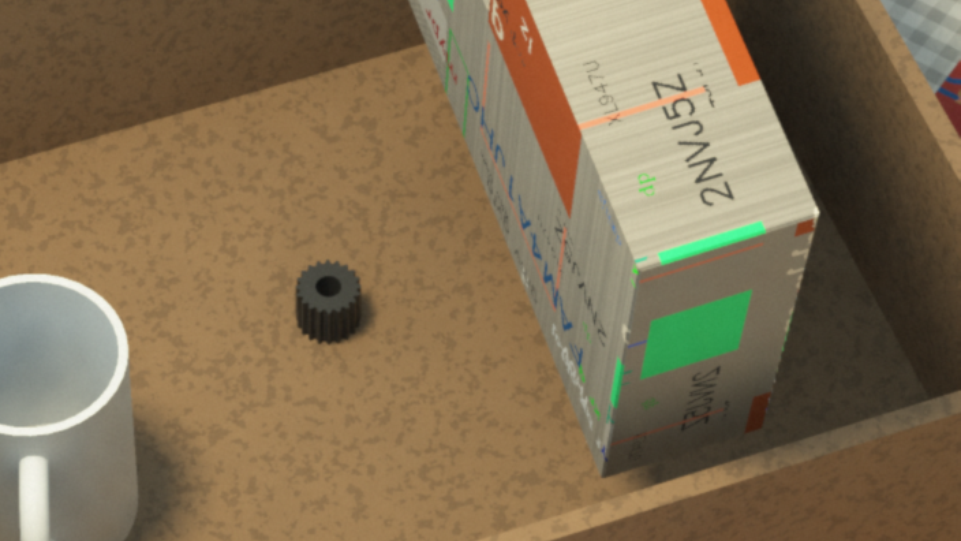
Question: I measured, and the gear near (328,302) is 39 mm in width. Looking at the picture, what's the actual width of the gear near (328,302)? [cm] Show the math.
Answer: Actual size = 3.9 cm, as given
So the width is 3.9 cm.
